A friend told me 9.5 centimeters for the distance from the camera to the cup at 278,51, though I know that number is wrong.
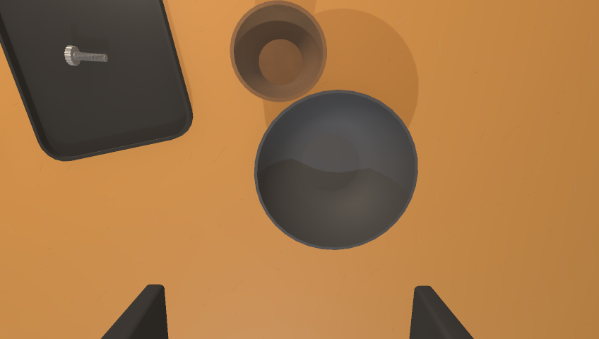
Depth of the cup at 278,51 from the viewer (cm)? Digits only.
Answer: 37.6
